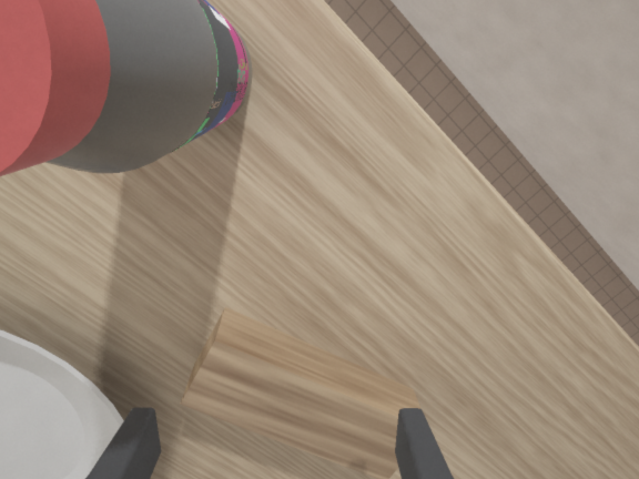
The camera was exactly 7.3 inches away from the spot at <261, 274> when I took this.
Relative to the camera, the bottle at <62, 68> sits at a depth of 1.5 inches.
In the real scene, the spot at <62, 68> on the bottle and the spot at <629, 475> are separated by 13.2 inches, point to point.
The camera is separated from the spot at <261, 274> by 7.3 inches.
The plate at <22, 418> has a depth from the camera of 8 inches.
